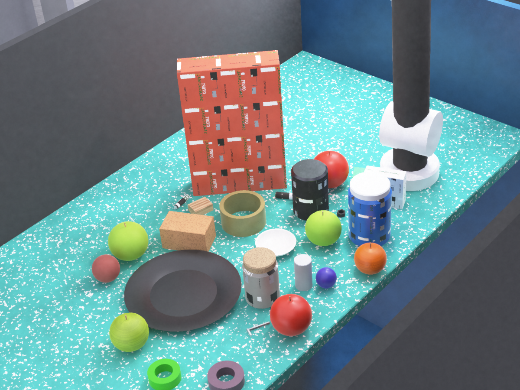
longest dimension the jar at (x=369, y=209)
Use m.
0.14

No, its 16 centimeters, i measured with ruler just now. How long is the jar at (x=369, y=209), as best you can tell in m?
0.16

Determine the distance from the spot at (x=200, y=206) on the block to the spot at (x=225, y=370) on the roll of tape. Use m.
0.53

